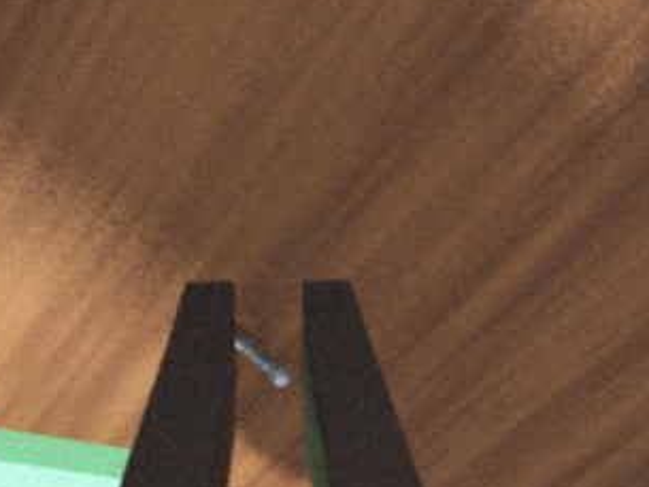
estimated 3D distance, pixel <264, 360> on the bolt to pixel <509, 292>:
5 cm
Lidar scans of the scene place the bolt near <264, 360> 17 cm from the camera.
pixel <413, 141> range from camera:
15 cm
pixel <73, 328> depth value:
17 cm
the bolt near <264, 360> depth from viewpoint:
17 cm
